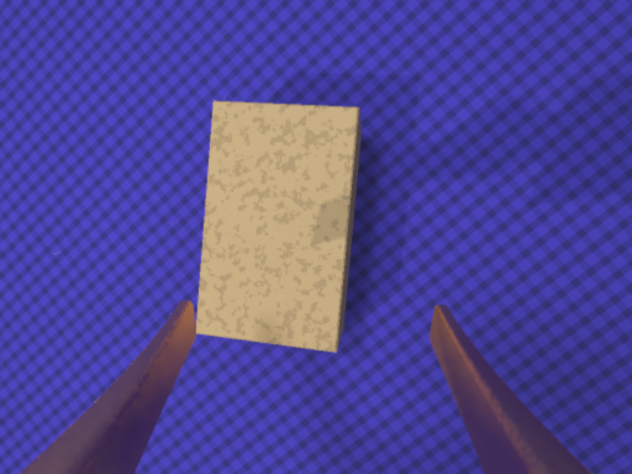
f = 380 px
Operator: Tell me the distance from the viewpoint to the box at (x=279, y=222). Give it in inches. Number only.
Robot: 6.8
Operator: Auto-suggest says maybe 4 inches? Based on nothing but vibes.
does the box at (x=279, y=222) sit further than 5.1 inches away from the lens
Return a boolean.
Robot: true
